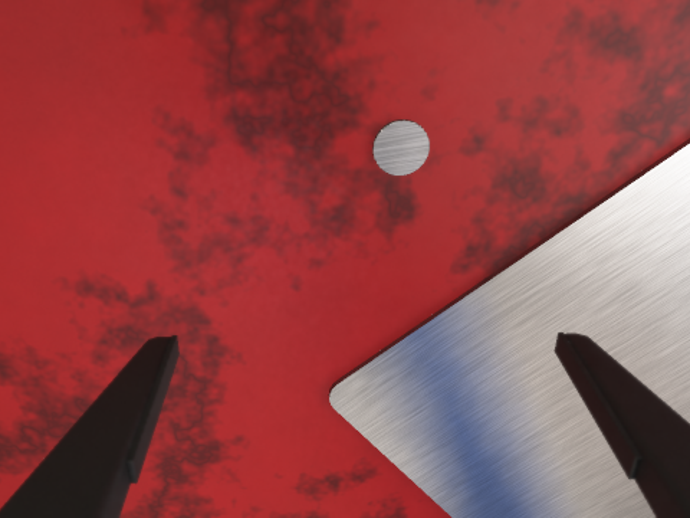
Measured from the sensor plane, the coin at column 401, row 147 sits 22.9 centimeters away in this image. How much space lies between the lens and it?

22.9 centimeters

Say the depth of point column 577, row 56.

Around 22.2 centimeters

